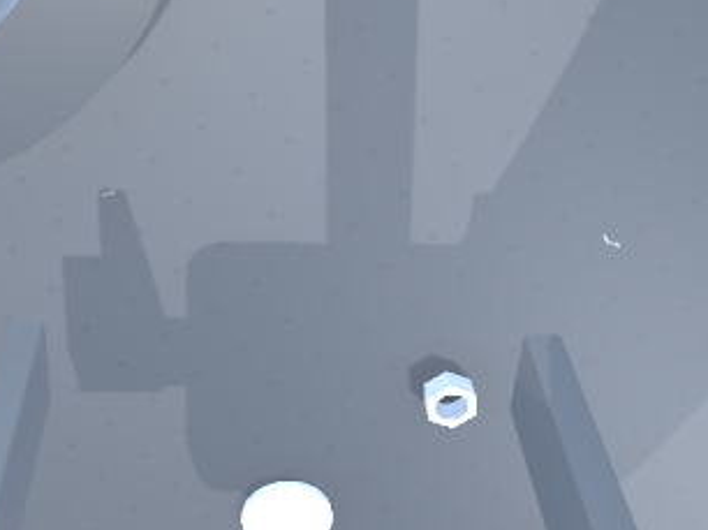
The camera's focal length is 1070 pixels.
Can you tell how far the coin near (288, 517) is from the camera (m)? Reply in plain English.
I'd estimate 0.244 m.
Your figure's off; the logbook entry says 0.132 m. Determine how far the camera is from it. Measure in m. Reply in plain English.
The camera is 0.132 m from the coin near (288, 517).
